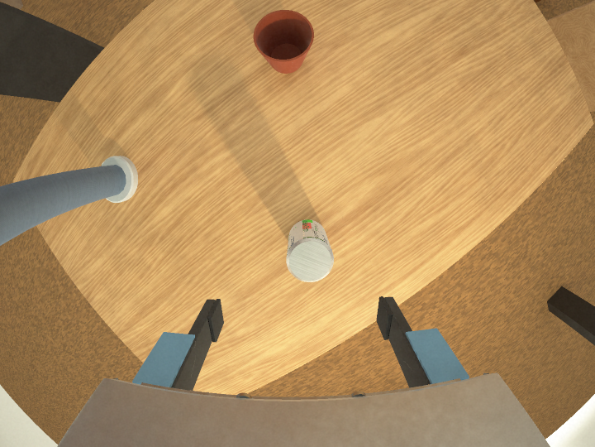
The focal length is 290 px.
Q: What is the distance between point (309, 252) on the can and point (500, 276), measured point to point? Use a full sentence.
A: The Euclidean distance from point (309, 252) on the can to point (500, 276) measures 1.661 m.
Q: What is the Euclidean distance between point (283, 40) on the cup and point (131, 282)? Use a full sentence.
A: Point (283, 40) on the cup and point (131, 282) are 0.555 m apart.
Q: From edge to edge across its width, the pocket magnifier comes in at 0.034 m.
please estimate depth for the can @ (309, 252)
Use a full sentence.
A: The depth of the can @ (309, 252) is 0.391 m.
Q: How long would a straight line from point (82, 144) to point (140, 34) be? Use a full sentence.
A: The direct distance between point (82, 144) and point (140, 34) works out to 0.252 m.
